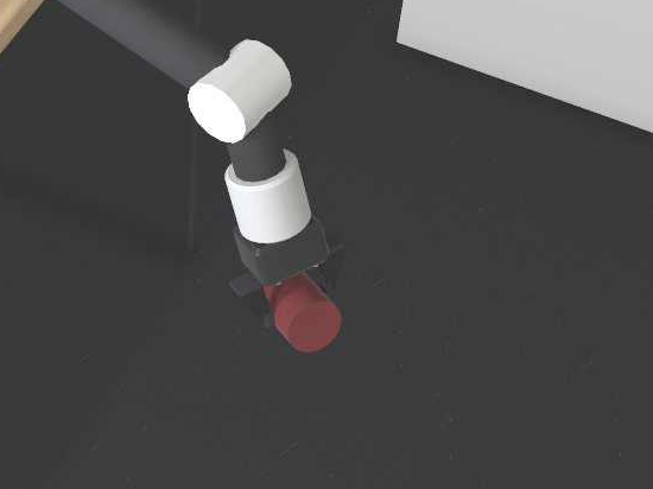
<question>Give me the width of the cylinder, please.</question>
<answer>Approximately 0.06 m.</answer>
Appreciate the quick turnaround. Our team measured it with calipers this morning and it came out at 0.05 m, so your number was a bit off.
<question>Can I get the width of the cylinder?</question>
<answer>You said it's 0.05 m.</answer>
